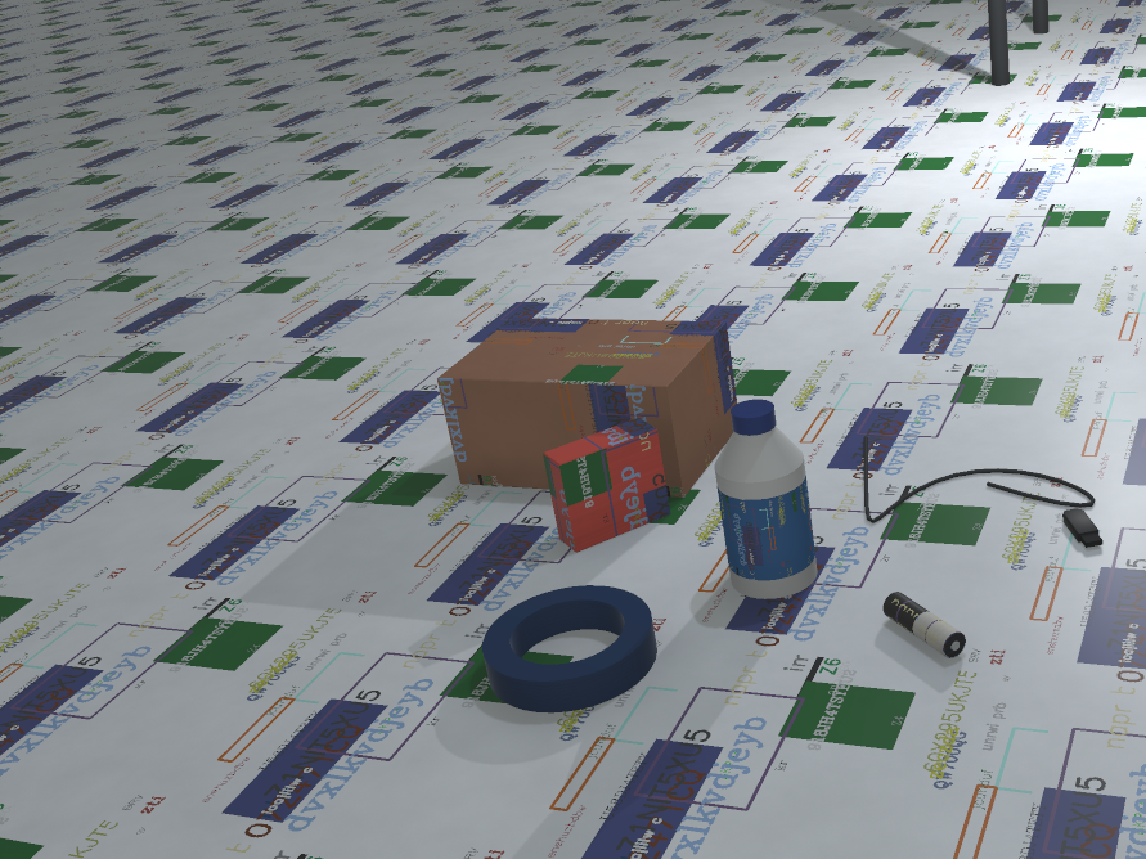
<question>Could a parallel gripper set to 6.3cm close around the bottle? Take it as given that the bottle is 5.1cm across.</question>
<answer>Yep</answer>
